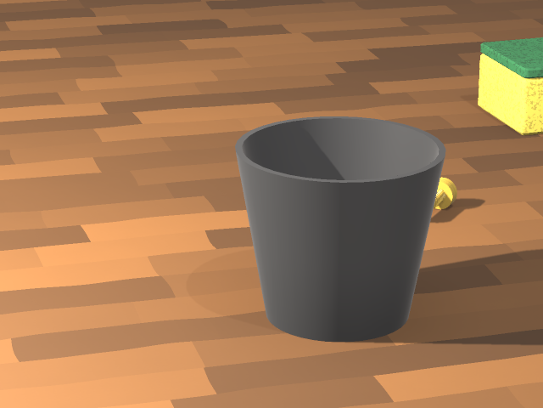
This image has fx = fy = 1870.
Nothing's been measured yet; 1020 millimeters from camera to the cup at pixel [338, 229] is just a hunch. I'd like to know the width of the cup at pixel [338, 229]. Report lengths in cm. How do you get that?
Depth ≈ 80.2 cm
Opposite edges: (250, 229), (428, 229)
Size in pixels = 428 - 250 = 178 px
True size = depth · size in pixels / focal length = 80.2 · 178 / 1870 = 7.6 cm
